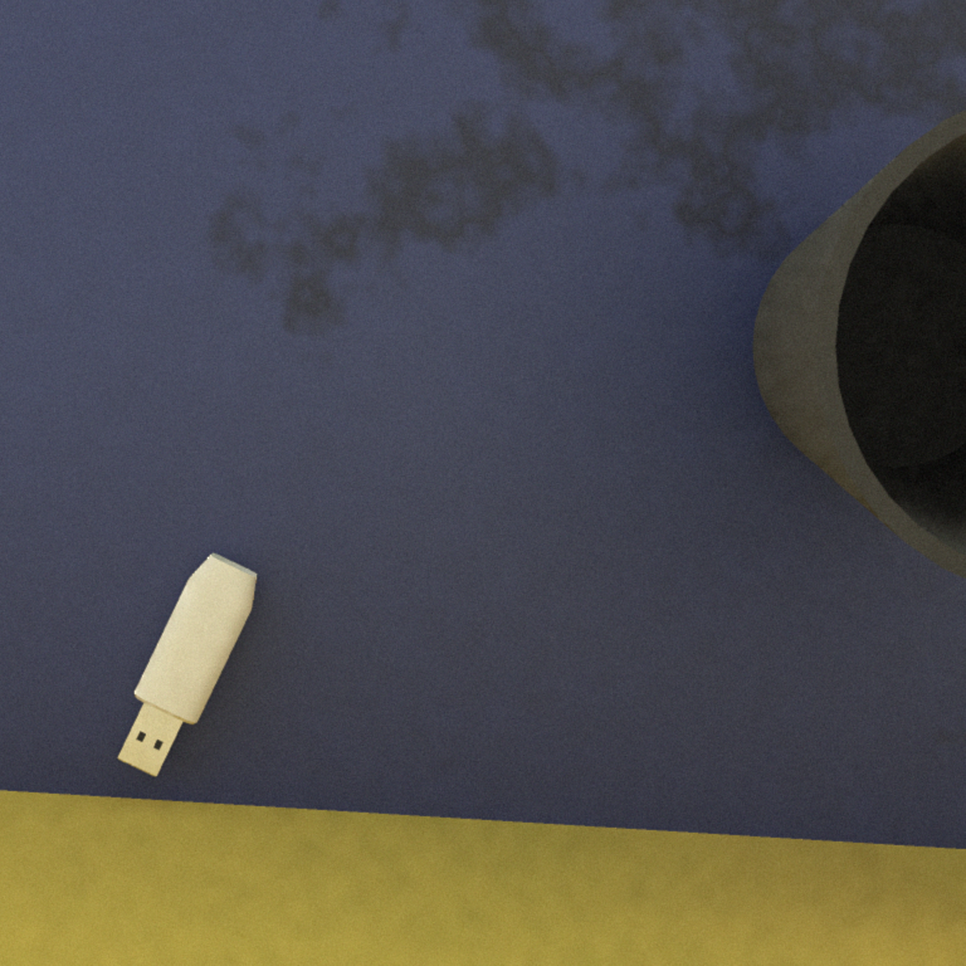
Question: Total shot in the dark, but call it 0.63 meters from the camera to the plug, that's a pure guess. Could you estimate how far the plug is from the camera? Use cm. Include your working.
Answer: Actual size ≈ 1.3 cm
Endpoints: (155, 650), (216, 680)
Size in the image = sqrt((216 - 155)^2 + (680 - 650)^2) = 68 px
Focal length ≈ 2440 px
Distance = focal length * actual size / size in the image = 2440 * 1.3 / 68 = 46.6 cm
